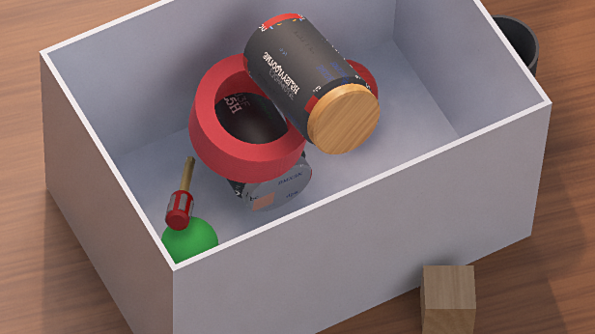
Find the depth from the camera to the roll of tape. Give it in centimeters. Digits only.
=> 315
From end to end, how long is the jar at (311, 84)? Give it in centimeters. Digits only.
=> 14
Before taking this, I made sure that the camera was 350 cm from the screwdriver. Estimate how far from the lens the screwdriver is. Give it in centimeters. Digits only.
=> 350
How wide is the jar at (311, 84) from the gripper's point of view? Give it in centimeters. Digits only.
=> 8
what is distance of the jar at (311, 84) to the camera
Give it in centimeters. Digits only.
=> 338
